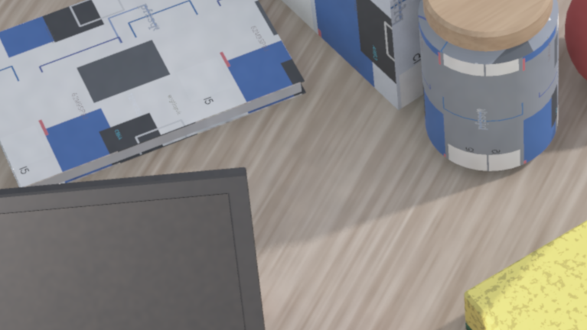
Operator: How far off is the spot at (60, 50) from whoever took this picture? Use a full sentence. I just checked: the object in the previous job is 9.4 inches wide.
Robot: The spot at (60, 50) sits 54.4 inches from the camera.
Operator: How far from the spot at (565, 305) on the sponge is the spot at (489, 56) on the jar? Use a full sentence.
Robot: The straight-line distance between the spot at (489, 56) on the jar and the spot at (565, 305) on the sponge is 5.3 inches.
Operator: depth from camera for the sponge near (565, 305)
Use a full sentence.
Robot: The z-distance from the camera to the sponge near (565, 305) is 47.7 inches.
